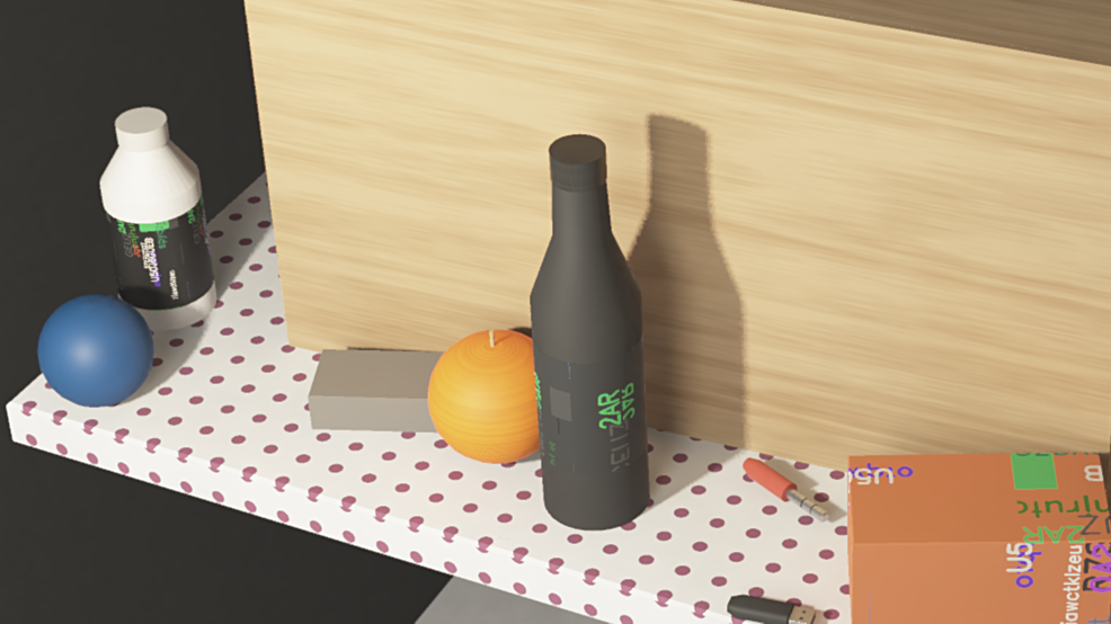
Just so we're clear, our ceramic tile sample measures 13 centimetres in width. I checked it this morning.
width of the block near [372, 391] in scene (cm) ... 7
